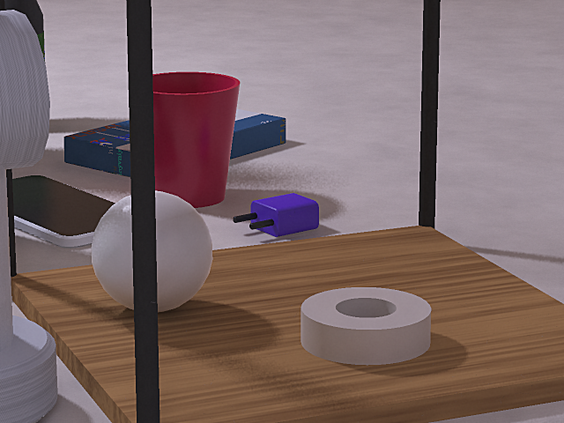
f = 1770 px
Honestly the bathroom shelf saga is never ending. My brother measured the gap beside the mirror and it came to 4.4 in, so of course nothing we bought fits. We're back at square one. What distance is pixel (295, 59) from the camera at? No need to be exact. 68 in
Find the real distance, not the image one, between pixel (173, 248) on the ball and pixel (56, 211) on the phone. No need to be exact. 10 in
